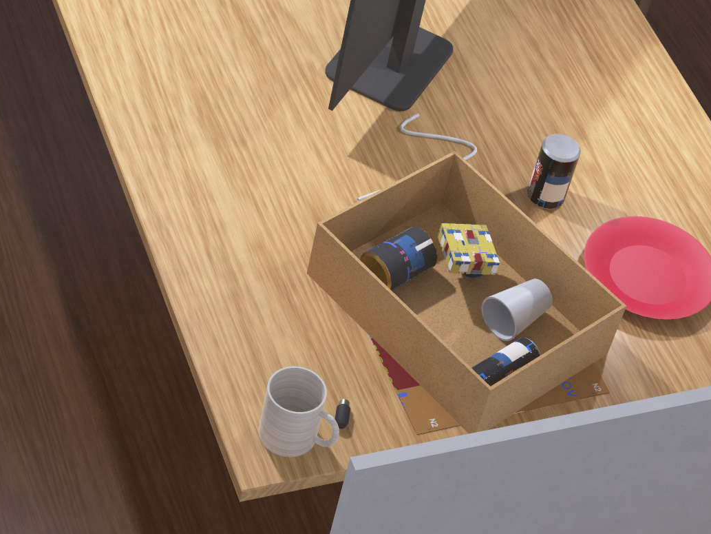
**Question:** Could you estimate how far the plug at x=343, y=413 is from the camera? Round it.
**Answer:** ~10 ft

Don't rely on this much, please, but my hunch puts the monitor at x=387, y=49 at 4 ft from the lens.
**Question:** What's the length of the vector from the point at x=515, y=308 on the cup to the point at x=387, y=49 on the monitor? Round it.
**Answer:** ~2 ft

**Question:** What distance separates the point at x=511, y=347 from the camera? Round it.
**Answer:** ~10 ft

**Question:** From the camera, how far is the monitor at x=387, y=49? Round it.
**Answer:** ~12 ft

